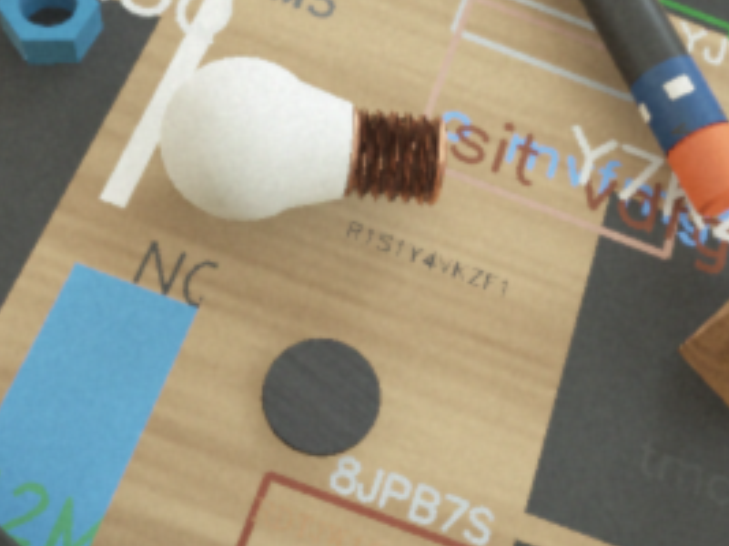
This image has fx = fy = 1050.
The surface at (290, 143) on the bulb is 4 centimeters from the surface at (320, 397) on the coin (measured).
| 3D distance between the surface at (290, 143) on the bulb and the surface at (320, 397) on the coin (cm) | 4 |
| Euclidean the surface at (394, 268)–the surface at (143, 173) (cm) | 5 |
